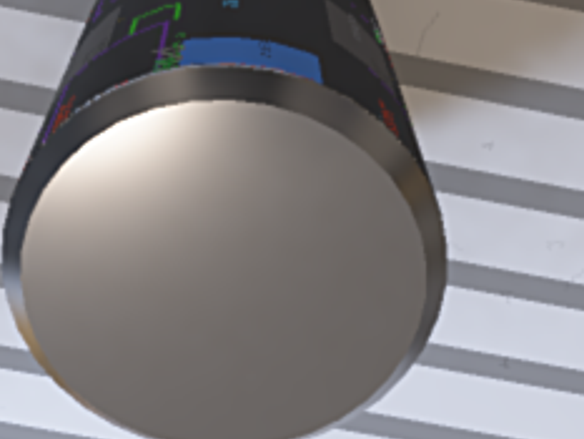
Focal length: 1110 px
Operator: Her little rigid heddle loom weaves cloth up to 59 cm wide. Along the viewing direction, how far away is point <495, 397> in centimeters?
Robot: 33 cm
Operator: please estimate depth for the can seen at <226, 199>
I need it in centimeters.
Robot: 17.3 cm
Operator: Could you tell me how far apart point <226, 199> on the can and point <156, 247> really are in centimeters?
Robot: 1.4 cm
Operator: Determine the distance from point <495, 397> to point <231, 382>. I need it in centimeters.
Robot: 15.8 cm
